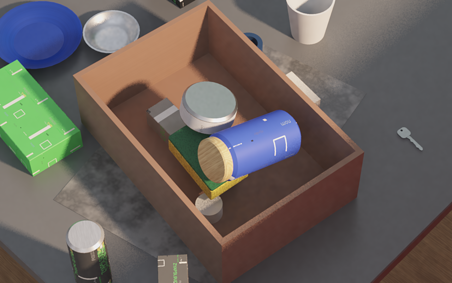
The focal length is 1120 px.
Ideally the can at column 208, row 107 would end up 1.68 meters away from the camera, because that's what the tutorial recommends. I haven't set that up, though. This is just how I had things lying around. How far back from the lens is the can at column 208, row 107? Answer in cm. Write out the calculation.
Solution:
True size ≈ 8.4 cm
Opposite edges: (181, 101), (235, 114)
Size in the image = sqrt((235 - 181)^2 + (114 - 101)^2) = 56 px
Depth = focal length * true size / size in the image = 1120 * 8.4 / 56 = 168.0 cm
